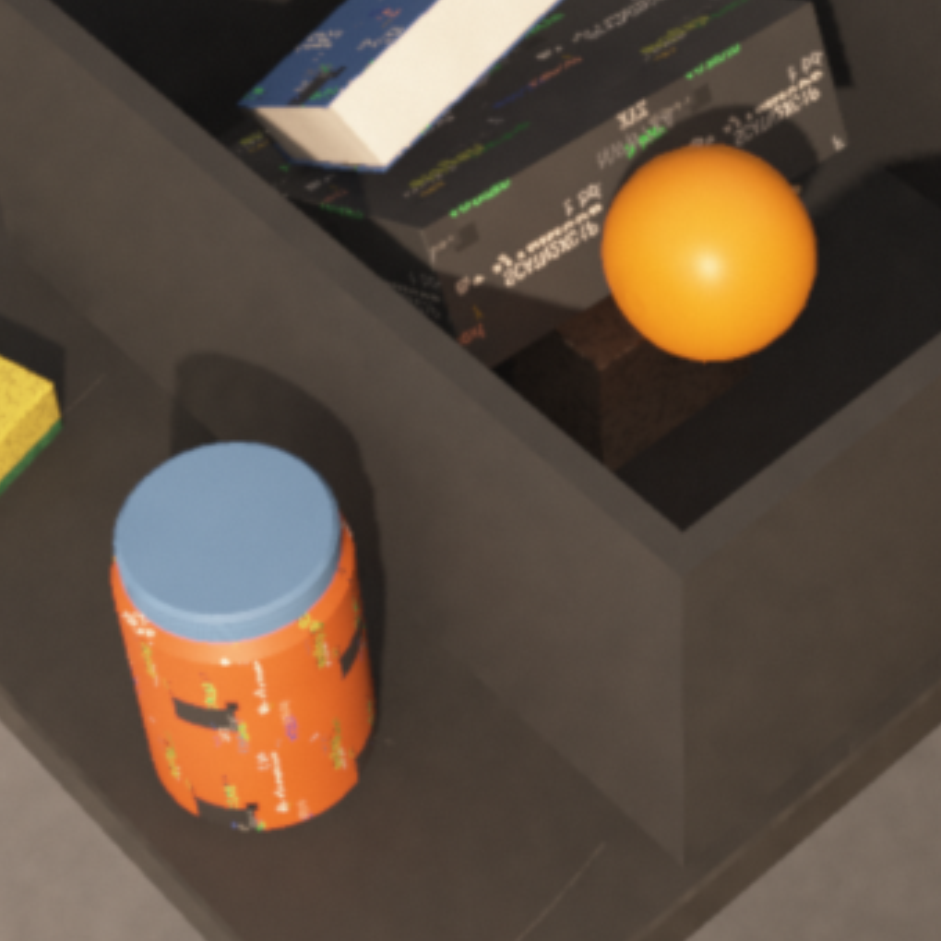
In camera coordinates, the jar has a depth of 39.5 inches.
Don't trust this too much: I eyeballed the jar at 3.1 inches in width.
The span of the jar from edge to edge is 3 inches.
